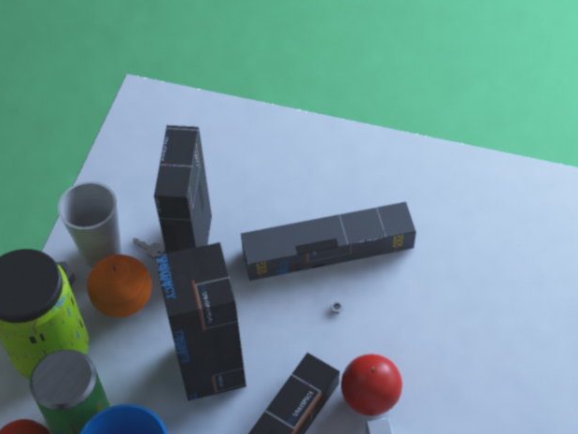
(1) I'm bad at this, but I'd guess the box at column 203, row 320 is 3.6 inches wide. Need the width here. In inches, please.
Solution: 2.6
